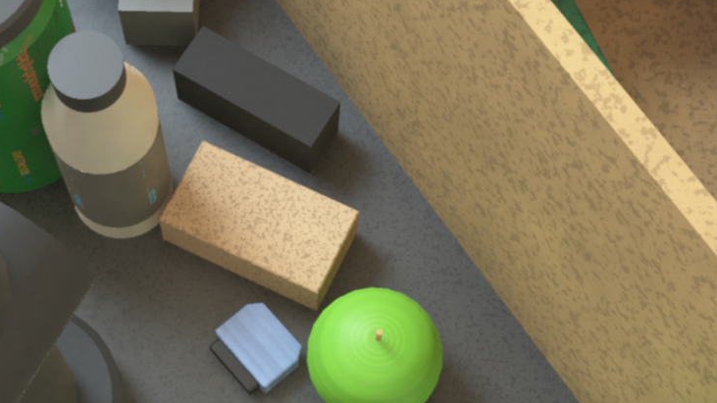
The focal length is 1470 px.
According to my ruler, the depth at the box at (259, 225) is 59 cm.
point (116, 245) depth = 61 cm
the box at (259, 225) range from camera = 59 cm
